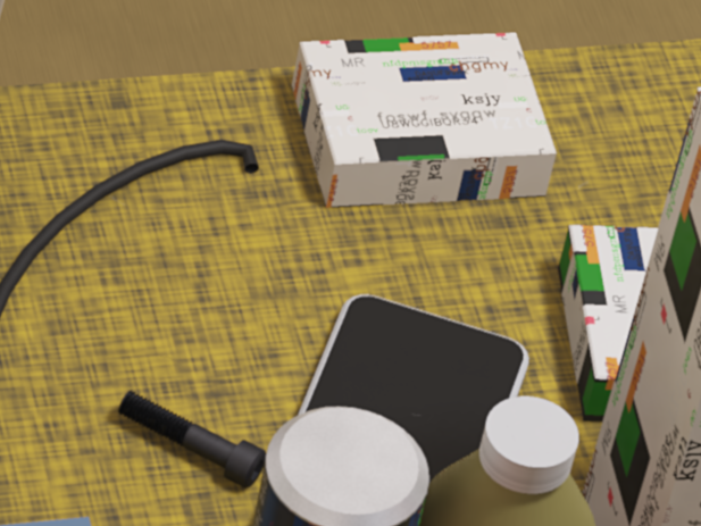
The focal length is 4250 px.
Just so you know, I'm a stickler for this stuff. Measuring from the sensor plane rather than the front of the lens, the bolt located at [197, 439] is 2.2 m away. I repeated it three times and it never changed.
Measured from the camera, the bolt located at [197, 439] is 2.2 m away.
